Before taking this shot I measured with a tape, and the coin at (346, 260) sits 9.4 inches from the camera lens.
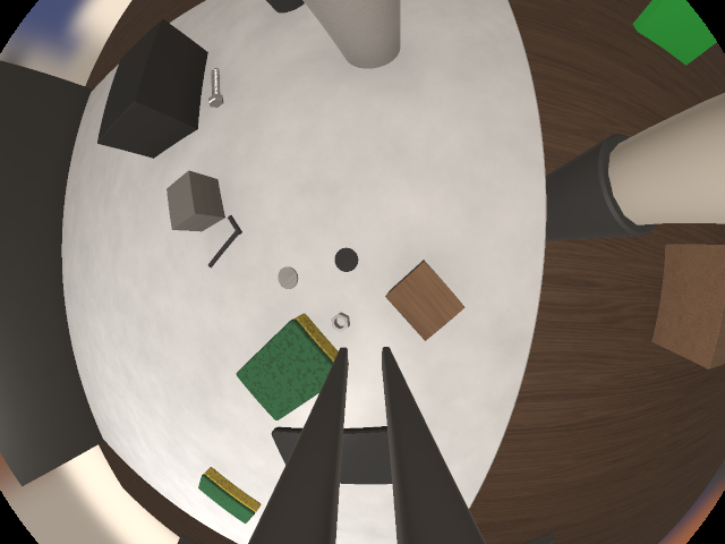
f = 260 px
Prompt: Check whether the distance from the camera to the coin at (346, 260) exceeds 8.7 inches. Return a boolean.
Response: true

